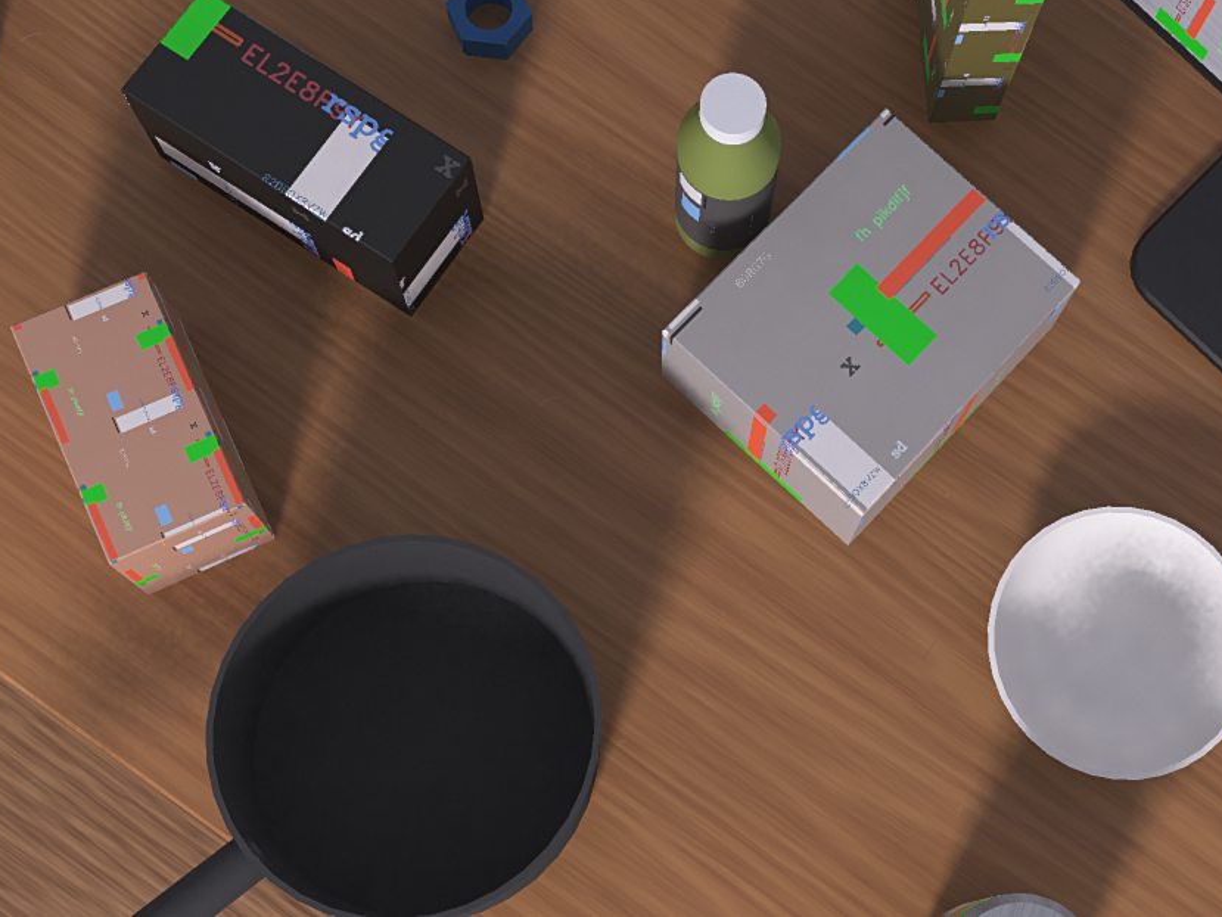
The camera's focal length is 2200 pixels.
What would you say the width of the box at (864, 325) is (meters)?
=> 0.171 metres
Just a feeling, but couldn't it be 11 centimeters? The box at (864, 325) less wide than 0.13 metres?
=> no
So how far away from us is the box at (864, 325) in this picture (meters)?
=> 1.053 metres
